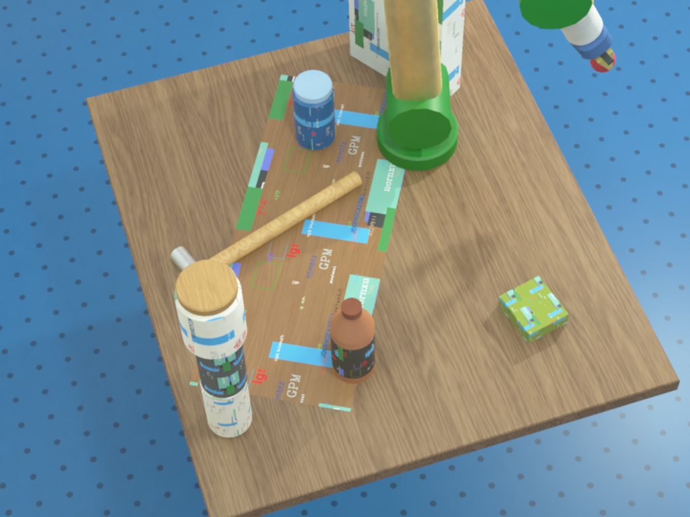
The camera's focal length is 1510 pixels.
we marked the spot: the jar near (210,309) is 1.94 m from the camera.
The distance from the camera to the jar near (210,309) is 1.94 m.
